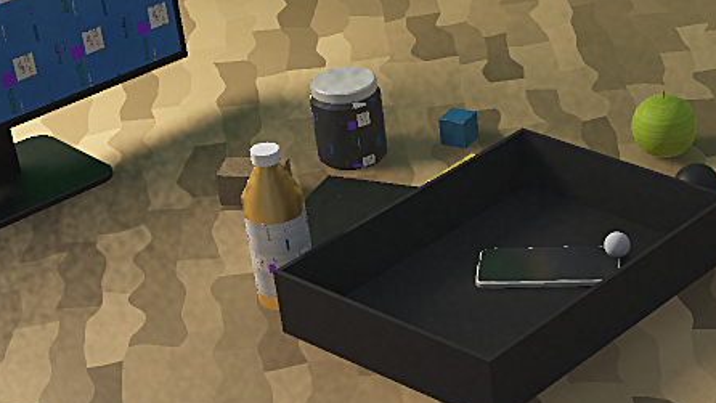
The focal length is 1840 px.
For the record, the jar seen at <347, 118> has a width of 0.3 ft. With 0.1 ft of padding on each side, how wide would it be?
0.5 ft.
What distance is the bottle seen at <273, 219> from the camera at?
Roughly 7 ft.
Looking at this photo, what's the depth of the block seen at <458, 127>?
Roughly 8.3 ft.
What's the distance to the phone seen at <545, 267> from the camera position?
Roughly 7.3 ft.
